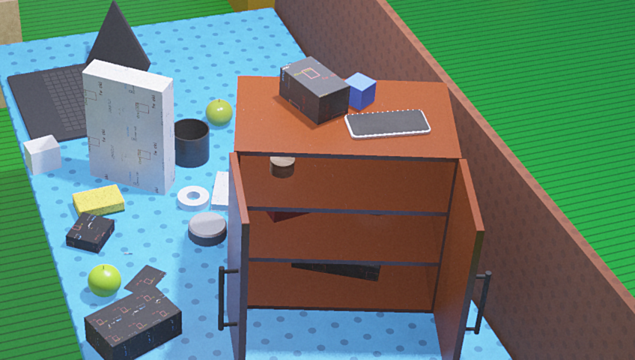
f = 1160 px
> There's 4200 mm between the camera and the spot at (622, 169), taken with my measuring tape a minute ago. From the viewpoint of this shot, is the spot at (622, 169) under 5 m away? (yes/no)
Yes
